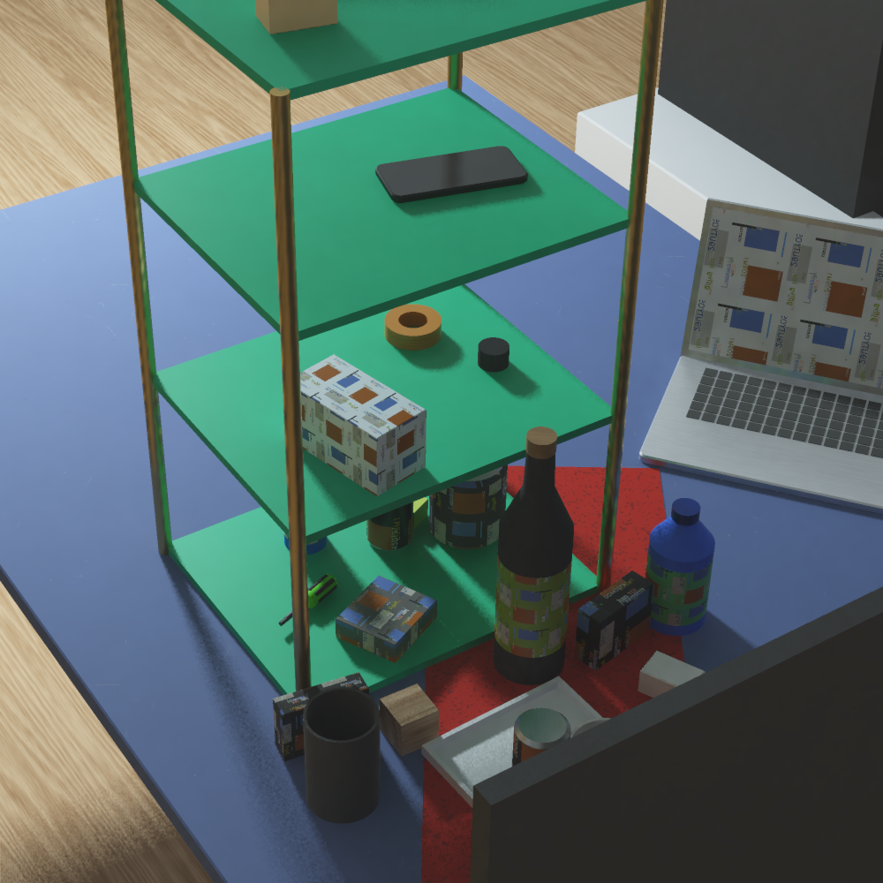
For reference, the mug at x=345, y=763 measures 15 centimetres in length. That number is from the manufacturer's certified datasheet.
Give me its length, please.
That's given as 15 centimetres.
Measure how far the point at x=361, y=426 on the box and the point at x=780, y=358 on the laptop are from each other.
90 centimetres
